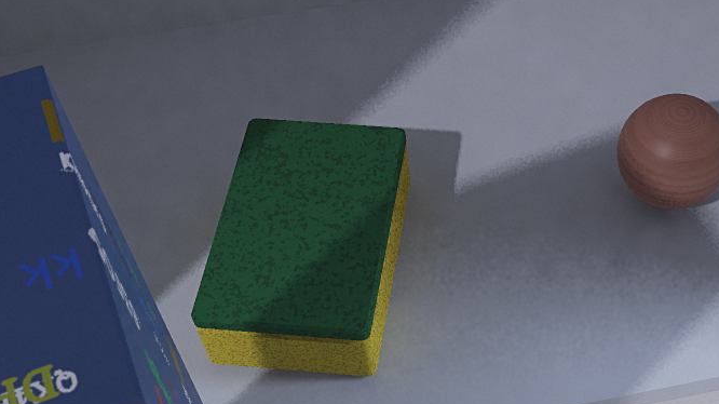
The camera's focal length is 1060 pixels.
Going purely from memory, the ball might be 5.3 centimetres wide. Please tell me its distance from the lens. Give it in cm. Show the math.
True size ≈ 4.2 cm
Opposite edges: (633, 192), (715, 110)
Size in pixels = √((715 - 633)² + (192 - 110)²) = 116 px
Distance from the camera = focal length · true size / size in pixels = 1060 · 4.2 / 116 = 38.4 cm
